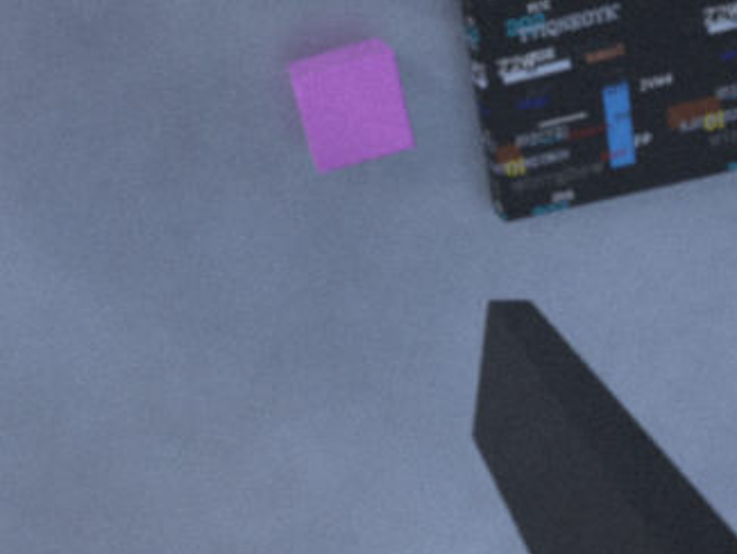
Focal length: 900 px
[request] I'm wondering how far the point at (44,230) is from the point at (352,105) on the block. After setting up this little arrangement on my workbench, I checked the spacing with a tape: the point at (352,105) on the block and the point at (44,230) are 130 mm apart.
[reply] 130 mm
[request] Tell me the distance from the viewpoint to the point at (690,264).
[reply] around 378 mm
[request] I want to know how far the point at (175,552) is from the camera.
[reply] around 398 mm
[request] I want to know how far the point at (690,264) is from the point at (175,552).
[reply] around 245 mm
